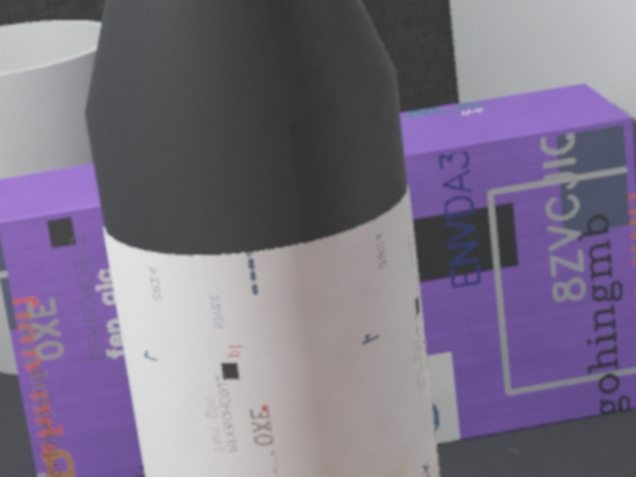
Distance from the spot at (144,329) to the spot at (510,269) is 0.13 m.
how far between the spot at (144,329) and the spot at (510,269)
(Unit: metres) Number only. 0.13
